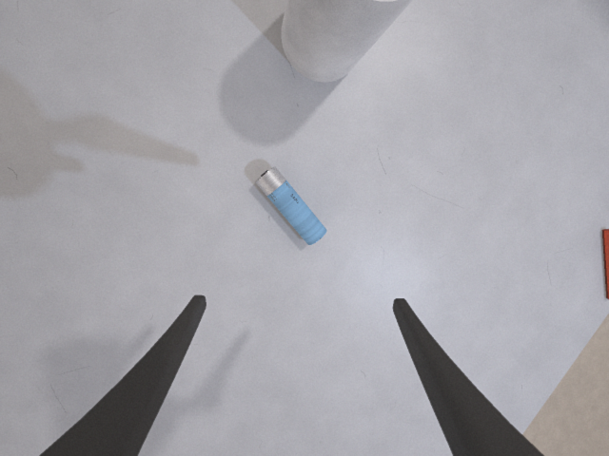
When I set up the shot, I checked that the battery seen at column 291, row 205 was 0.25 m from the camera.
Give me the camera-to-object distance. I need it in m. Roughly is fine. 0.25
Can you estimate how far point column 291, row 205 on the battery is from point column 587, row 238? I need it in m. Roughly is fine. 0.34
